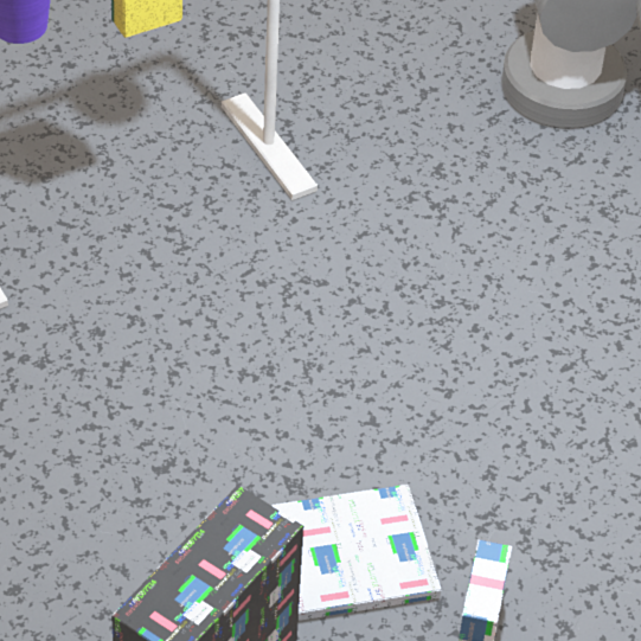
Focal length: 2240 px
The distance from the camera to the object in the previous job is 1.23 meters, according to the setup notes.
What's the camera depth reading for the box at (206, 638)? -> 1.75 meters
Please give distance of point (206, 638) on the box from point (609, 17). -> 0.9 meters
